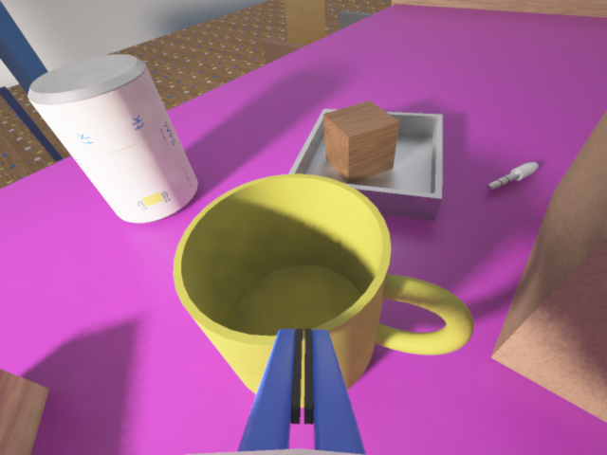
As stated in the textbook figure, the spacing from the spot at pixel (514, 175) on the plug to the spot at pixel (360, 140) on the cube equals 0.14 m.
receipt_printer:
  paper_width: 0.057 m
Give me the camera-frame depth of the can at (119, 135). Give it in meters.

around 0.221 m

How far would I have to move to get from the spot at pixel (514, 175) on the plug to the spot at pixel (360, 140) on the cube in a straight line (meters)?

0.14 m

